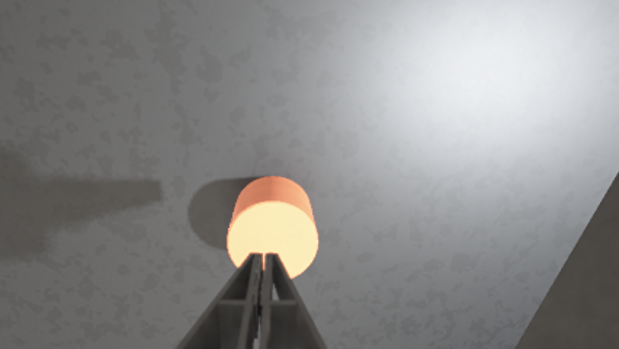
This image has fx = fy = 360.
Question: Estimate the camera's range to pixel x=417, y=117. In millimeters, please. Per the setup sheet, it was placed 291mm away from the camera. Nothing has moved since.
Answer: 291mm

